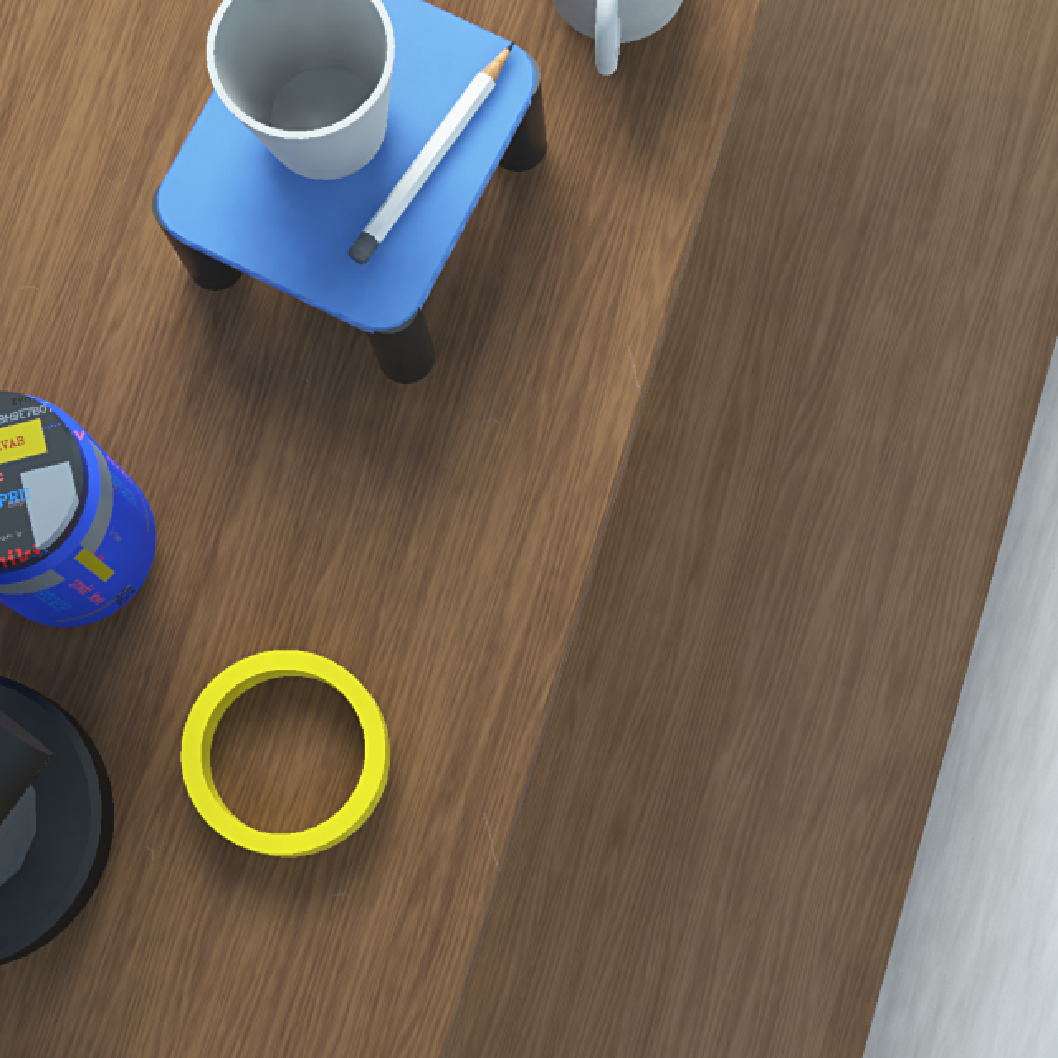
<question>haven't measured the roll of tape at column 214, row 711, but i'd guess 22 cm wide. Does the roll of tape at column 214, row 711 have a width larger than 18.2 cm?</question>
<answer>no</answer>
